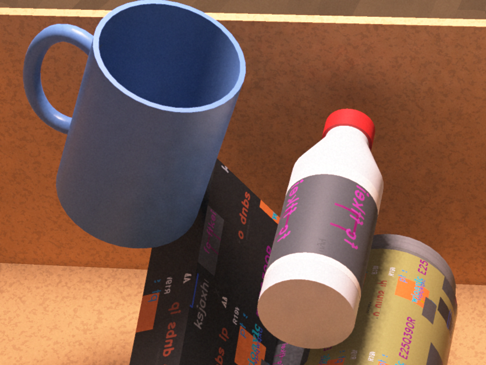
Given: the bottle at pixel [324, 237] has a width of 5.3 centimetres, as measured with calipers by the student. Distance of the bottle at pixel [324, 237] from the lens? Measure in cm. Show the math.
Actual size = 5.3 cm (as stated)
Edges: (280, 218), (373, 238)
Apparent size = √((373 − 280)² + (238 − 218)²) = 95 px
Focal length ≈ 2090 px
Depth = focal length × actual size ÷ apparent size = 2090 × 5.3 ÷ 95 = 116.6 cm
